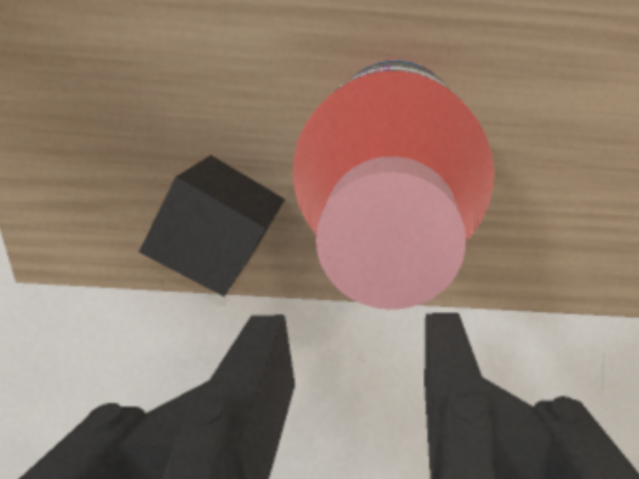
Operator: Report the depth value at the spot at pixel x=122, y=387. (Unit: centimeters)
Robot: ~33.2 cm.
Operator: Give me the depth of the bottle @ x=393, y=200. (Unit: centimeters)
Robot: ~9.2 cm.
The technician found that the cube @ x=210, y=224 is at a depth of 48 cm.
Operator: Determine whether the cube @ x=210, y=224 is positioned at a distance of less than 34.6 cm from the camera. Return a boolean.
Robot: False
